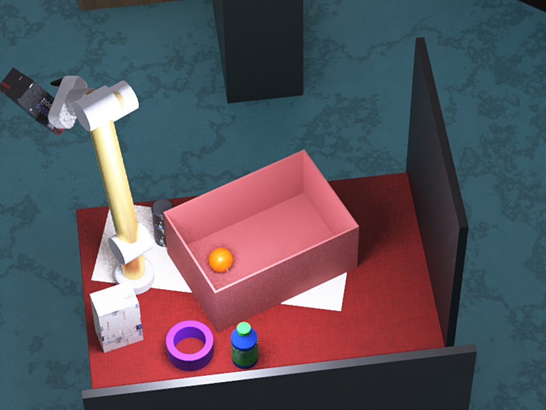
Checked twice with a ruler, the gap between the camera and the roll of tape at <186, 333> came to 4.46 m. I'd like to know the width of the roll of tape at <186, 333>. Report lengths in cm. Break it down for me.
Depth ≈ 446.0 cm, as given
Endpoints: (166, 348), (213, 343)
Size in pixels = √((213 − 166)² + (348 − 343)²) = 47 px
Focal length ≈ 1930 px
Real size = depth × size in pixels / focal length = 446.0 × 47 / 1930 = 10.9 cm
